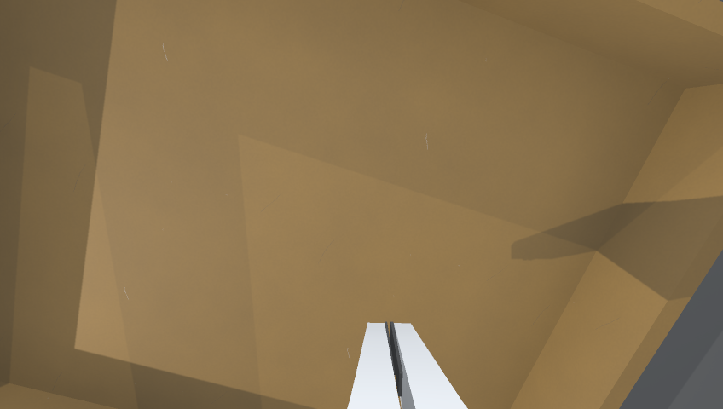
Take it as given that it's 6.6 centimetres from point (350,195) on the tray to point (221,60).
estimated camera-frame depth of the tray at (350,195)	11.8 centimetres
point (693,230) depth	9.4 centimetres
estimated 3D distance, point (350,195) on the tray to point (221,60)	6.6 centimetres
